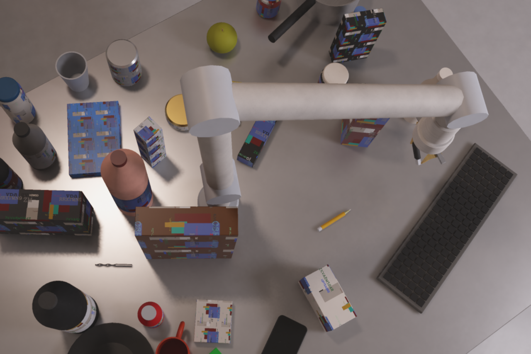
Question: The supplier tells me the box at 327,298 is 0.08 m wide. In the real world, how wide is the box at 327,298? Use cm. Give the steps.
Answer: Physical size = 8.0 cm (your figure)
There's nothing to calculate: the width is 8.0 cm.
